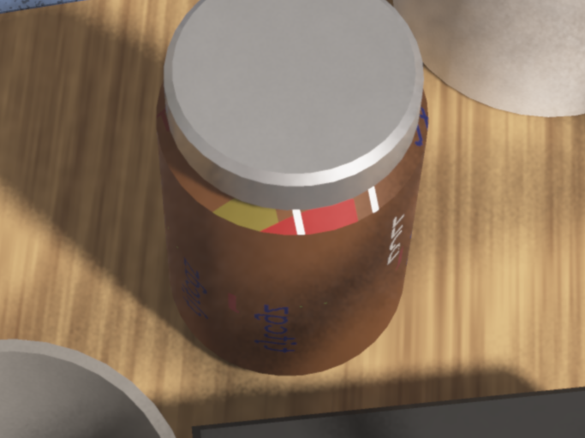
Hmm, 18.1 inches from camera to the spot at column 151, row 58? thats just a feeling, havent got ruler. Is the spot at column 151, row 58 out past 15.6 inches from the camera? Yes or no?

Yes

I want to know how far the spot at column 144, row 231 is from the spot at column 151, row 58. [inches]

Roughly 2.3 inches

